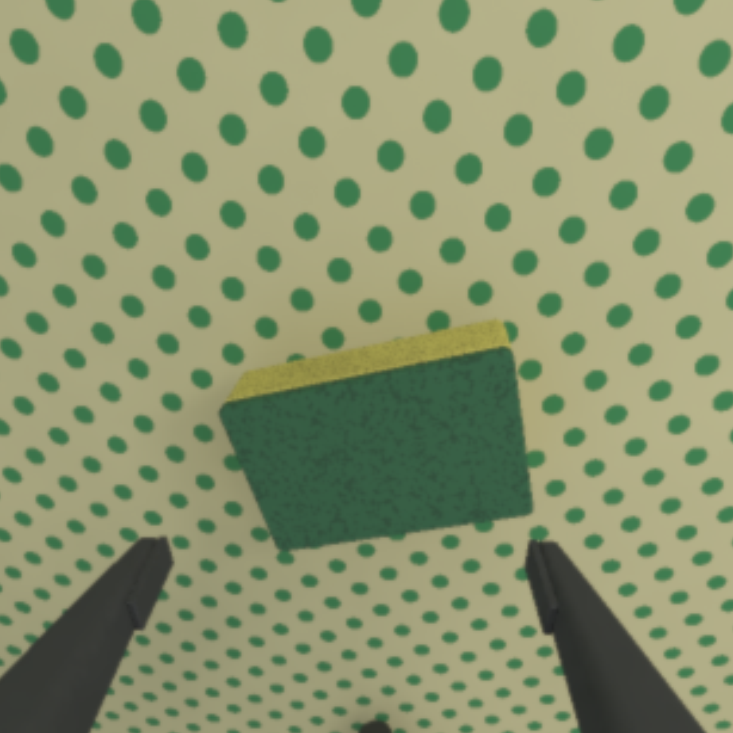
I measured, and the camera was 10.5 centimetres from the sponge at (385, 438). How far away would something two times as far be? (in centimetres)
That would be 21 cm.
